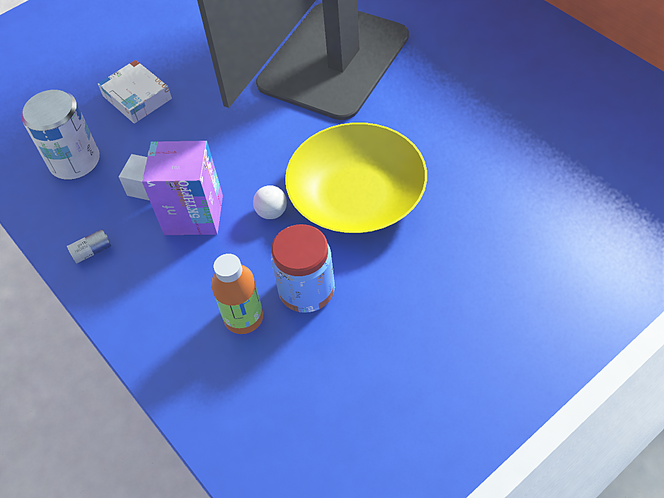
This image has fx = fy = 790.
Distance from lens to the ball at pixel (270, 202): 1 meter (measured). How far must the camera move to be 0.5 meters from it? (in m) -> 0.5 meters
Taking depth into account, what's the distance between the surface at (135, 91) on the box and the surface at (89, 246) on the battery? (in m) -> 0.27 meters
